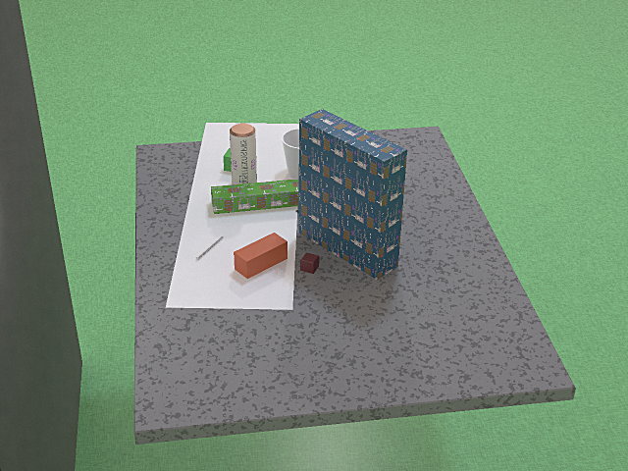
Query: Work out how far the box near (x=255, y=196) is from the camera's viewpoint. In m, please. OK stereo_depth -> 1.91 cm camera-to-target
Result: That 1.91 cm doesn't fit this picture. I'd estimate 1.91 m.
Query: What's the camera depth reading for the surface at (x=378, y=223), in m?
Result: The surface at (x=378, y=223) sits about 1.67 m away.
